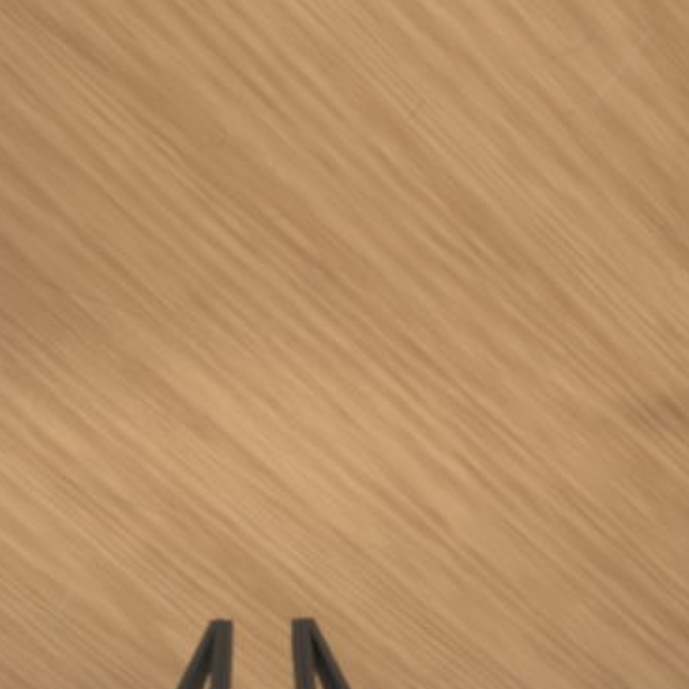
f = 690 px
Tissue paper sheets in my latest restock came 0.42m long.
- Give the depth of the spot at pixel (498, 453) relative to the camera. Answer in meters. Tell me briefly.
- About 0.24 m from the camera.
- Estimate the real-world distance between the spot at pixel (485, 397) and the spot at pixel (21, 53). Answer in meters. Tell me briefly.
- Straight line: 0.182 m.
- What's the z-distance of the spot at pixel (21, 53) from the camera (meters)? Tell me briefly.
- Approximately 0.201 m.
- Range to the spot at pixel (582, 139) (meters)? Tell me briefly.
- The spot at pixel (582, 139) sits about 0.206 m away.
